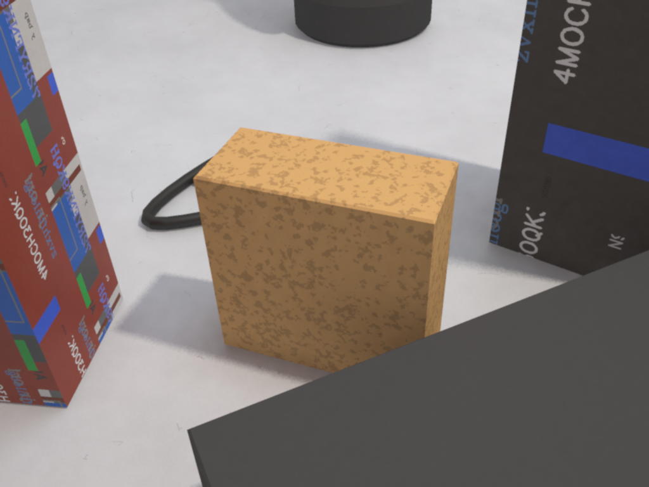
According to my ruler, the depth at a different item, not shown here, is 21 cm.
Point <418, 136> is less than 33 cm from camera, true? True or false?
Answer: false
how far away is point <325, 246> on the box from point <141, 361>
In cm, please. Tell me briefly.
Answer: About 10 cm, straight-line.
